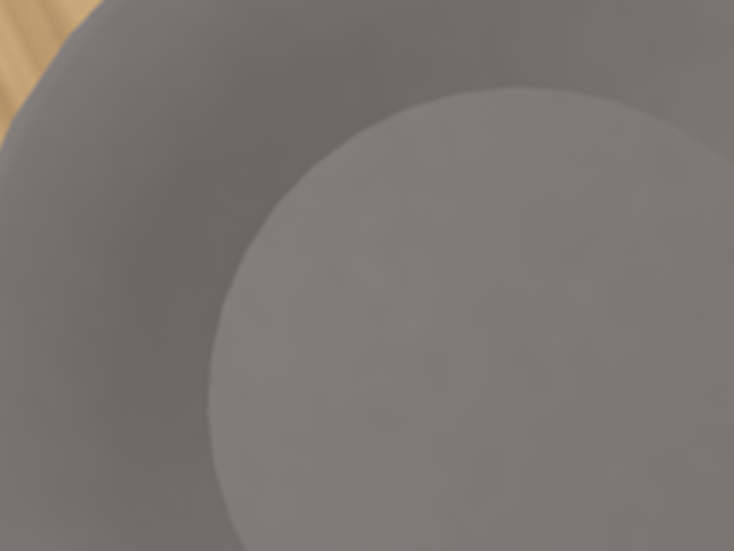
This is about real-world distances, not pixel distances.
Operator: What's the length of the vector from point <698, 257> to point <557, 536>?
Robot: 4.8 cm
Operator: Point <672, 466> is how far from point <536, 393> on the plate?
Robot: 2.3 cm
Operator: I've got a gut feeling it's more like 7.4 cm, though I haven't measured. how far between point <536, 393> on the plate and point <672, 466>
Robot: 2.3 cm
